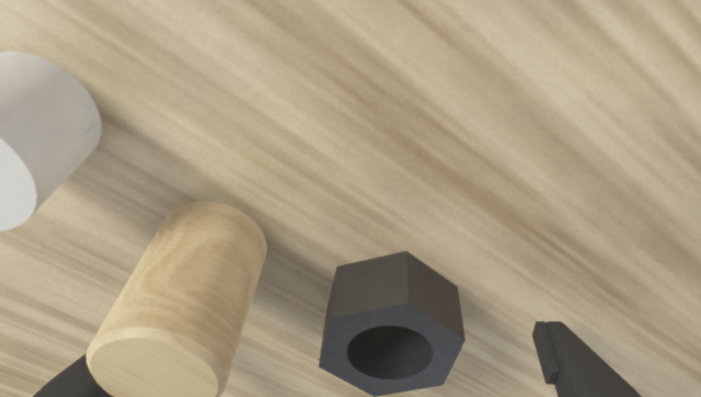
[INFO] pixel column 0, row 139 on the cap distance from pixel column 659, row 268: 142 mm
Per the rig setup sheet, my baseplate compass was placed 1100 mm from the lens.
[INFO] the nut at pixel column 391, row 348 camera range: 134 mm
